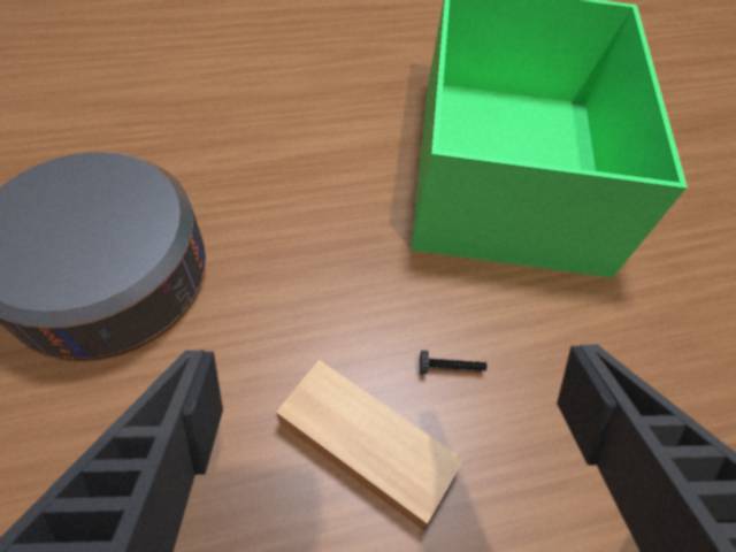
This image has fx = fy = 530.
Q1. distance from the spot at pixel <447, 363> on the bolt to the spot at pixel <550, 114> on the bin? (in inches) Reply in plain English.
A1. ~6.8 inches

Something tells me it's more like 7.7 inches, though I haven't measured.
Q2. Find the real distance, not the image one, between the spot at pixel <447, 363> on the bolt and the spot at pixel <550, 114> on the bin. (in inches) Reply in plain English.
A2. About 6.8 inches.

